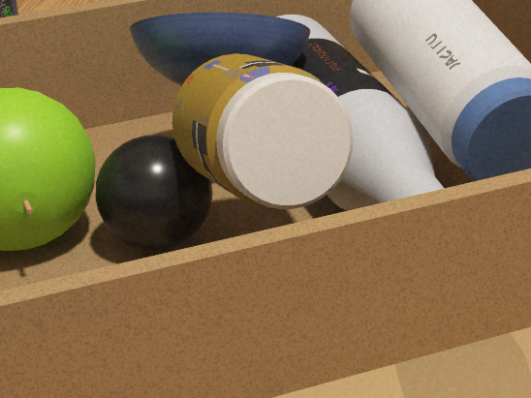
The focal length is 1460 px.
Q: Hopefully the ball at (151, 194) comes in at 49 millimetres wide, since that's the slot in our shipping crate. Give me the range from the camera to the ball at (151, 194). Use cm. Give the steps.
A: Actual size ≈ 5.0 cm
Edges: (109, 230), (187, 163)
Size in pixels = sqrt((187 - 109)^2 + (230 - 163)^2) = 103 px
Distance from the camera = focal length * actual size / size in pixels = 1460 * 5.0 / 103 = 70.9 cm
